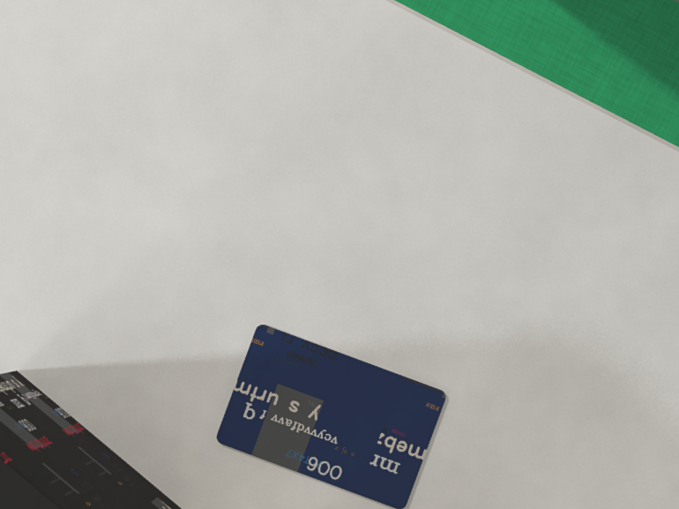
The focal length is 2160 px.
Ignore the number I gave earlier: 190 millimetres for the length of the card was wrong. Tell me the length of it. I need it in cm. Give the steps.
Distance ≈ 91.8 cm
Opposite edges: (237, 382), (425, 451)
Apparent size = √((425 − 237)² + (451 − 382)²) = 200 px
Physical size = distance × apparent size / focal length = 91.8 × 200 / 2160 = 8.5 cm
